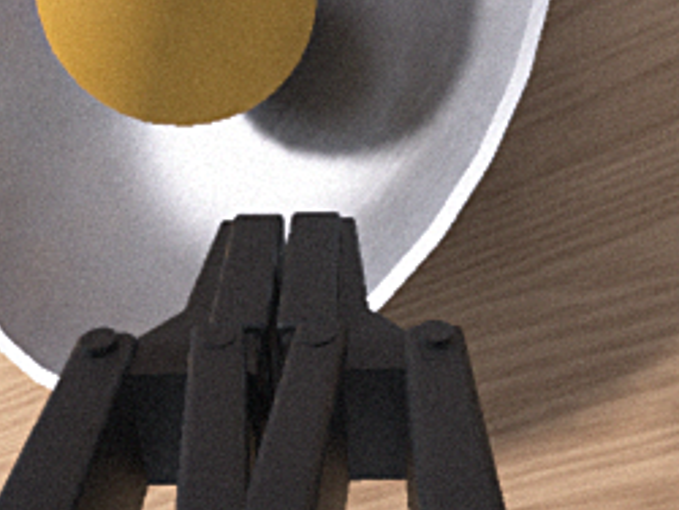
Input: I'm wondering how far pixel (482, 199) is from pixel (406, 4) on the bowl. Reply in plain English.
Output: It comes to 5.5 cm.
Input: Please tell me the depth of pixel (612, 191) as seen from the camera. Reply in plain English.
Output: About 19 cm from the camera.
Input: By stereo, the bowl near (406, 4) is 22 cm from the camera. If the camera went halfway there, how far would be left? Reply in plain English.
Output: It works out to 11 cm.
